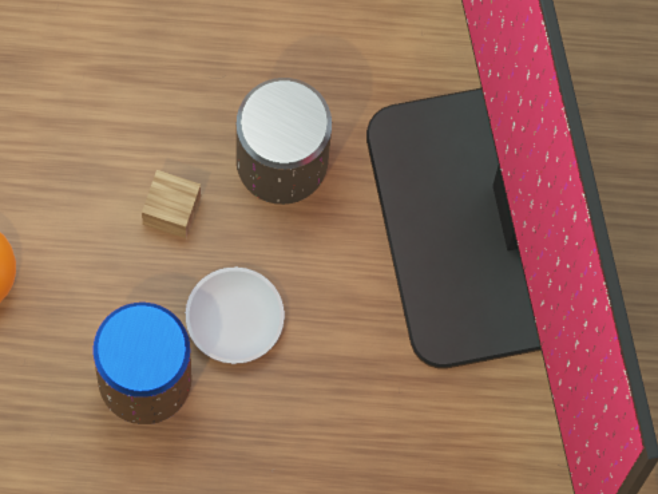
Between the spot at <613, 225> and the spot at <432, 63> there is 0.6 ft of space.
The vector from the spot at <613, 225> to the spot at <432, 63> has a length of 0.6 ft.
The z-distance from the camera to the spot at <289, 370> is 8.1 ft.
